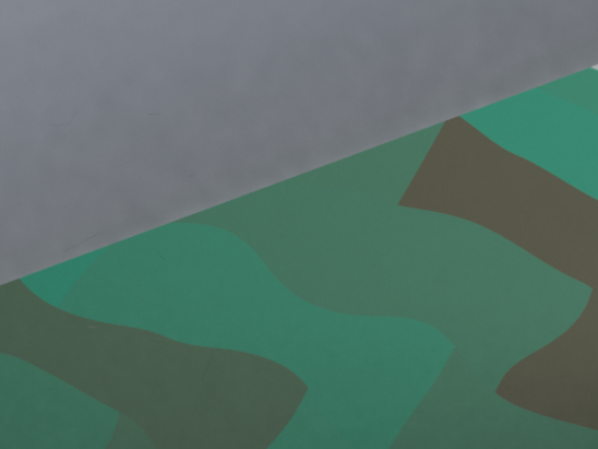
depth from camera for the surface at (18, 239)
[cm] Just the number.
22.8
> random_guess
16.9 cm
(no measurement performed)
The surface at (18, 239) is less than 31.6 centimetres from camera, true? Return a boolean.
true
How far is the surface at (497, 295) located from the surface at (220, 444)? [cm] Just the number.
10
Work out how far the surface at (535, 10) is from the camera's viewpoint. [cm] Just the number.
21.8
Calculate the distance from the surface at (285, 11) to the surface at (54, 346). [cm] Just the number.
41.8
